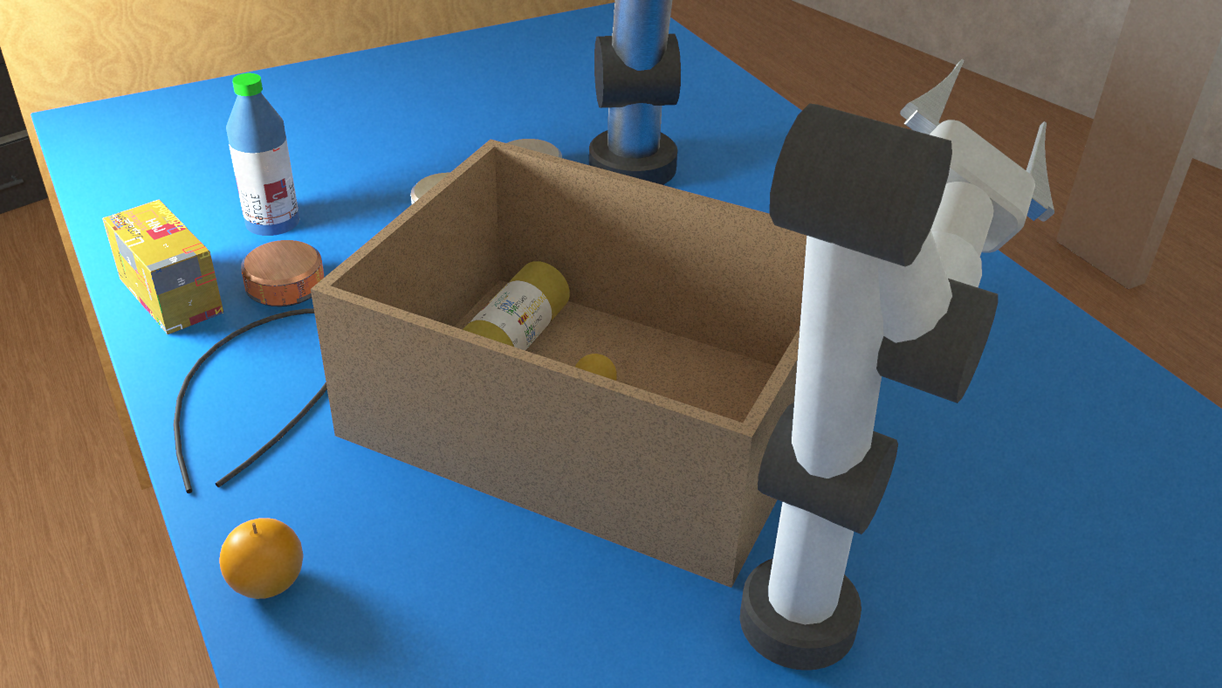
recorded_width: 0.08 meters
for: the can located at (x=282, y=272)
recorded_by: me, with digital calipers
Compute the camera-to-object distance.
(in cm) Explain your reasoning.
Real size ≈ 8.0 cm (as stated)
Edge pixels: (243, 279), (322, 266)
Apparent size = √((322 - 243)² + (279 - 266)²) = 80 px
Focal length ≈ 1170 px
Depth = focal length × real size / apparent size = 1170 × 8.0 / 80 = 117.0 cm
